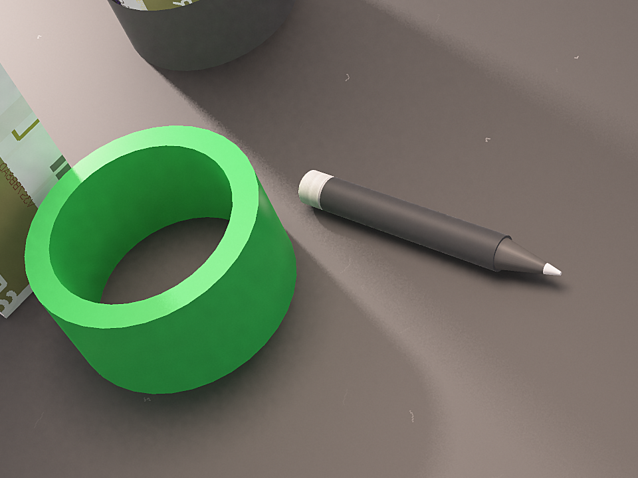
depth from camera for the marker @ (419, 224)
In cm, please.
Seen from the camera, the marker @ (419, 224) lies at a depth of 52.1cm.
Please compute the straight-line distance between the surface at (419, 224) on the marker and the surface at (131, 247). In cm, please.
The straight-line distance between the surface at (419, 224) on the marker and the surface at (131, 247) is 13.1cm.
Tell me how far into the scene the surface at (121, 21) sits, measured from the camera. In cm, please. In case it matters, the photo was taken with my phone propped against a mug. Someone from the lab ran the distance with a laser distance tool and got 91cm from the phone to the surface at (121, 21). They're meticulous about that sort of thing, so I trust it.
The z-distance from the camera to the surface at (121, 21) is 91cm.
